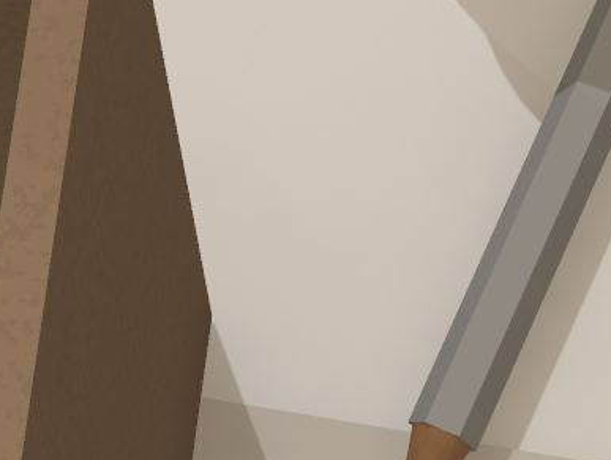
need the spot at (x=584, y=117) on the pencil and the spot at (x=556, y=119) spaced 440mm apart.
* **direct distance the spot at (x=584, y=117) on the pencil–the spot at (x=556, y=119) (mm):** 4
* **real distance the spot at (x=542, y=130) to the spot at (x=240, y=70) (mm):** 48
